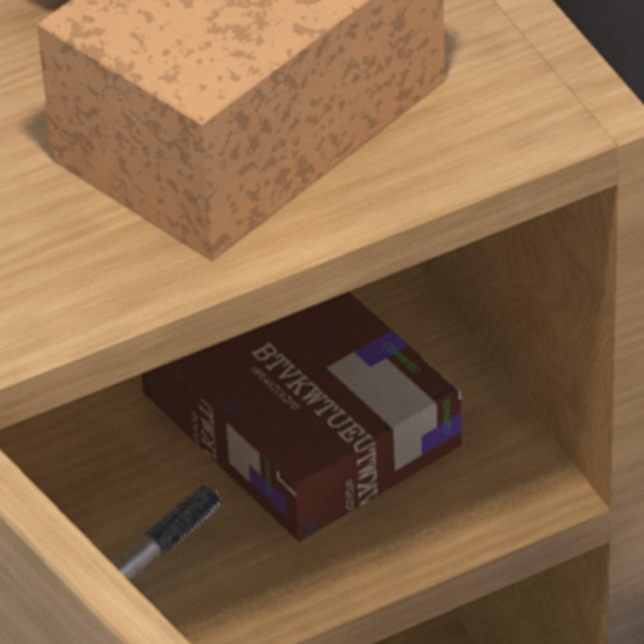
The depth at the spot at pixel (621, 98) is 125.4 cm.
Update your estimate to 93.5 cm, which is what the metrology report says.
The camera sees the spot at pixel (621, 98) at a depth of 93.5 cm.
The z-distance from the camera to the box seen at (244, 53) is 88.9 cm.
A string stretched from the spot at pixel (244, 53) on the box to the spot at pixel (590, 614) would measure 22.5 cm.
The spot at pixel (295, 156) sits 90.8 cm from the camera.
